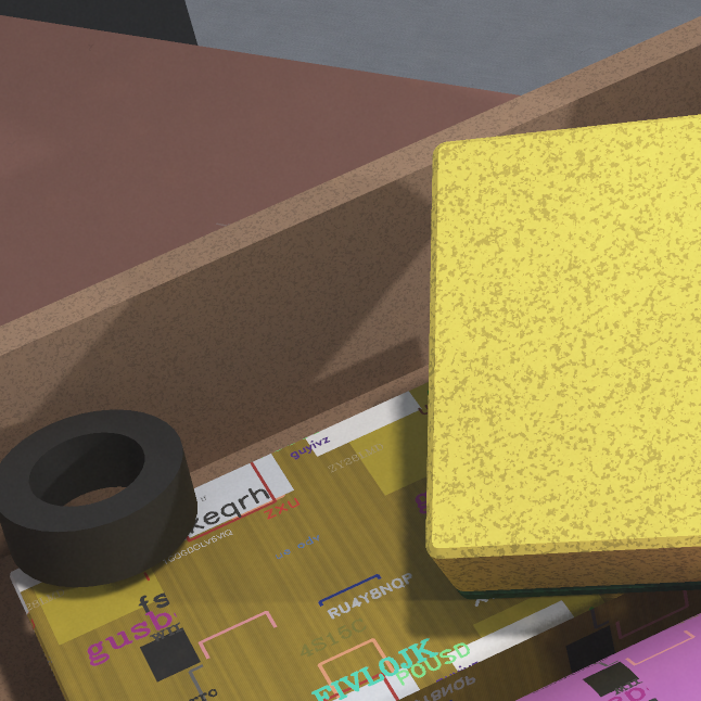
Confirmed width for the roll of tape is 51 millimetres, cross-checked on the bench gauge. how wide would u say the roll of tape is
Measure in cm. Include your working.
True span ~ 5.1 cm (as stated)
So the width is 5.1 cm.
